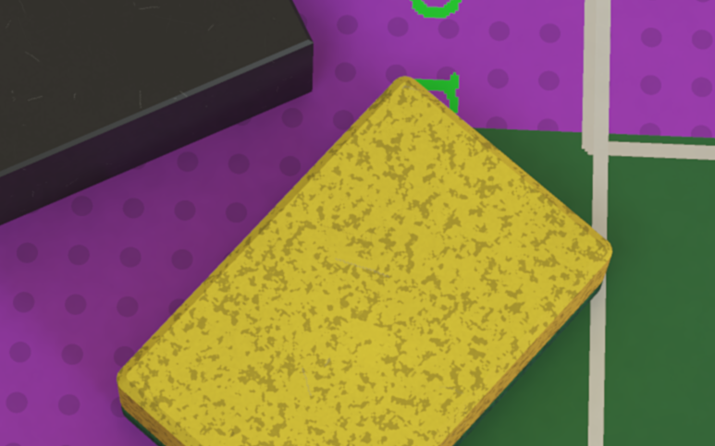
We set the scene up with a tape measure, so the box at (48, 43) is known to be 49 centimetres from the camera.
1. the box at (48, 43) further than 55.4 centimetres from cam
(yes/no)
No
